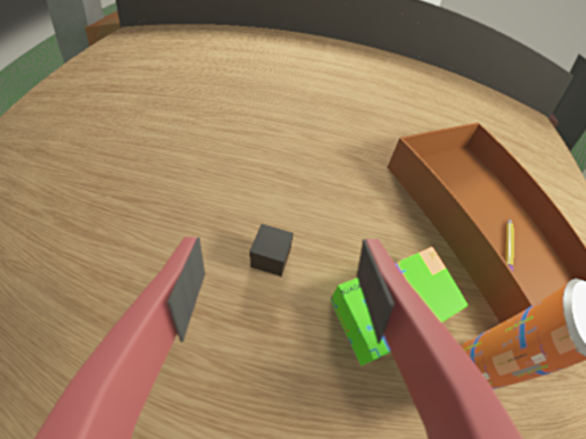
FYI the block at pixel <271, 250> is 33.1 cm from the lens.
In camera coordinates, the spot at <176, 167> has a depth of 44.9 cm.
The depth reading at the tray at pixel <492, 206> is 46.5 cm.
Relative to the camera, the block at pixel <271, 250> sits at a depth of 33.1 cm.
